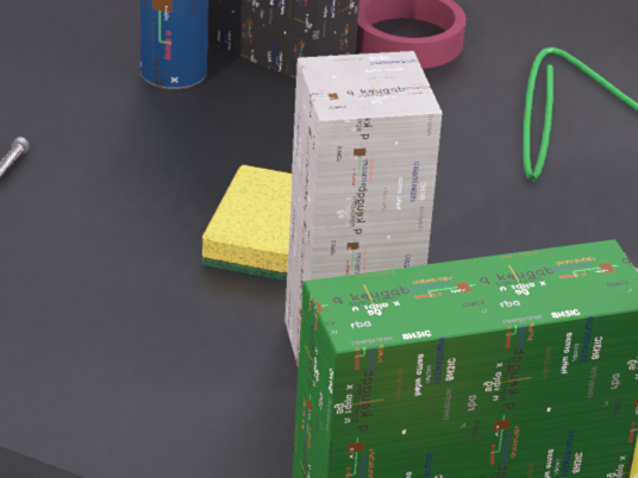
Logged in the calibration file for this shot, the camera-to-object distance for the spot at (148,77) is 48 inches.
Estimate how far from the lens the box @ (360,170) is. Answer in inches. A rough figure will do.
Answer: 36
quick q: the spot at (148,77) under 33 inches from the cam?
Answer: no
